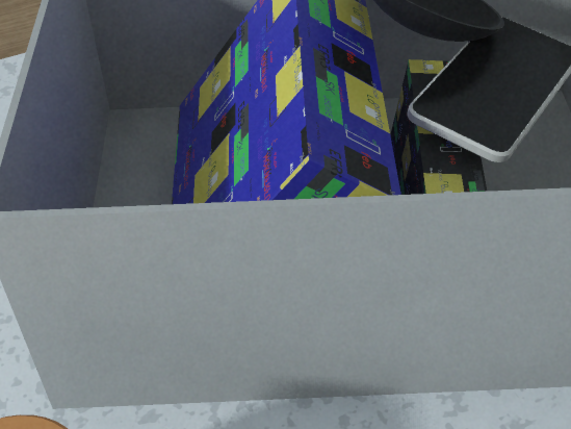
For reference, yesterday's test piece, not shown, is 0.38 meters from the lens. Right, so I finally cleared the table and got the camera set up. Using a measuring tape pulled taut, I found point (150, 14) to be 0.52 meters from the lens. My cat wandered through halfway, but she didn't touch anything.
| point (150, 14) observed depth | 0.52 meters. |
